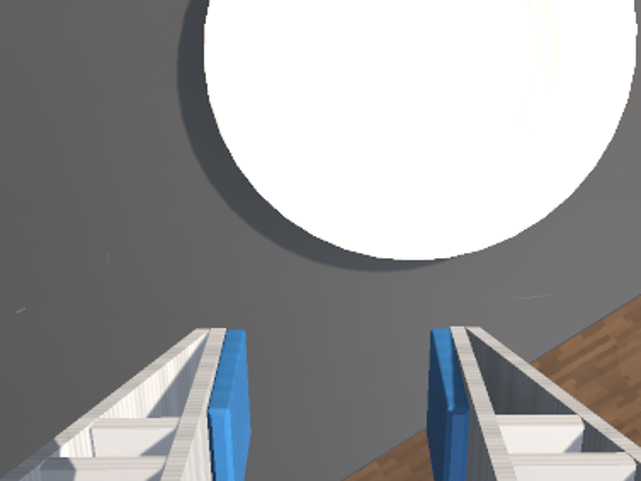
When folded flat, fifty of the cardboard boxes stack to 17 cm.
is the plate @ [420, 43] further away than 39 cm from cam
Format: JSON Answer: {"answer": false}
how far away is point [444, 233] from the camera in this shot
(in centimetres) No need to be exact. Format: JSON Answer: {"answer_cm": 35}
